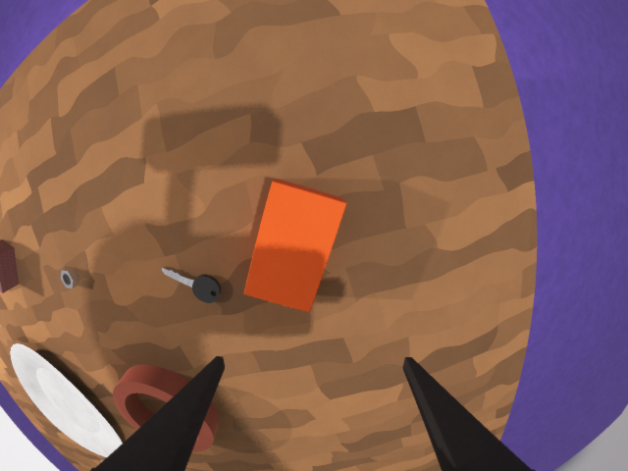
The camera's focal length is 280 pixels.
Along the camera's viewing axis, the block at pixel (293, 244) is 14.2 cm out.
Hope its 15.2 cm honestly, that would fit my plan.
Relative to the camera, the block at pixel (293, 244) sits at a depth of 14.2 cm.
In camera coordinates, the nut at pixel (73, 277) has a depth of 16.4 cm.
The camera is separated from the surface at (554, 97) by 70.1 cm.
